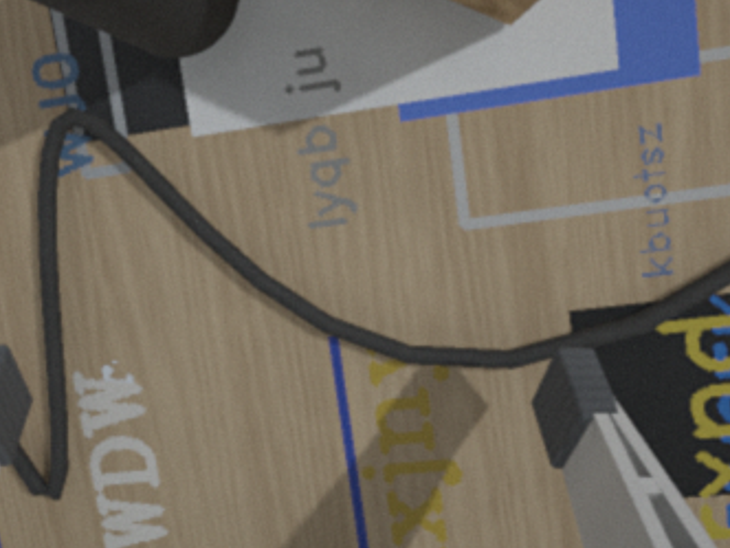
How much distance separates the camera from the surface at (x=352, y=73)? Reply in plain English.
It's about 146 mm away.
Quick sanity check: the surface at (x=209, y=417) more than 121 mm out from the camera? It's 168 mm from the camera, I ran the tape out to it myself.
yes
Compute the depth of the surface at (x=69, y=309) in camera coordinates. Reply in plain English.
It's 163 mm away.
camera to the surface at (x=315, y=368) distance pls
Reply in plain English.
It's 165 mm away.
